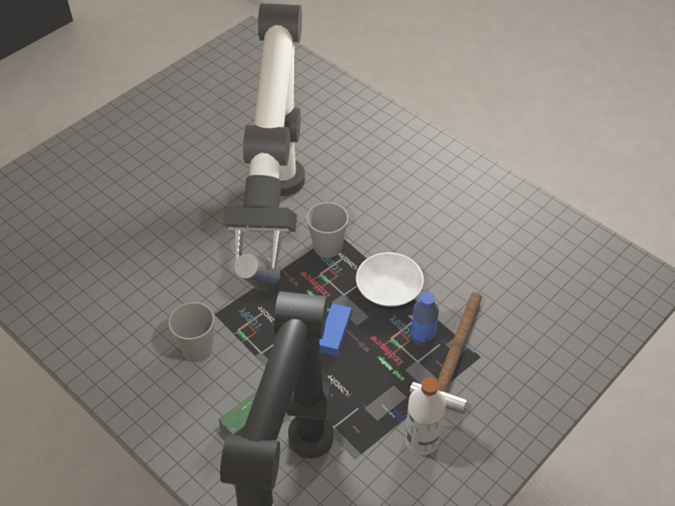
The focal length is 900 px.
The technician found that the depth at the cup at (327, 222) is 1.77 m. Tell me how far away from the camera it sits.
1.77 m
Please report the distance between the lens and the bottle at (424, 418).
approx. 1.4 m
